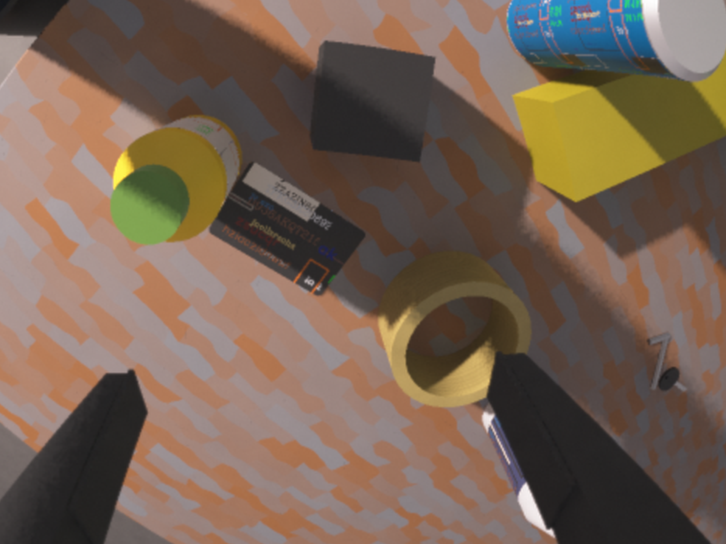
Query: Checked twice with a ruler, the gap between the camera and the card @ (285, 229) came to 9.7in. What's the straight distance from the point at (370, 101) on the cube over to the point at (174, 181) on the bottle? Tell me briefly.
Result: I get 3.4in.
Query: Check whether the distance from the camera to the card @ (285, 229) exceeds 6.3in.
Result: yes
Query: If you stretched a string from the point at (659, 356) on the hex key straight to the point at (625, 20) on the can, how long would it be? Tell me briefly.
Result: It comes to 11.7in.
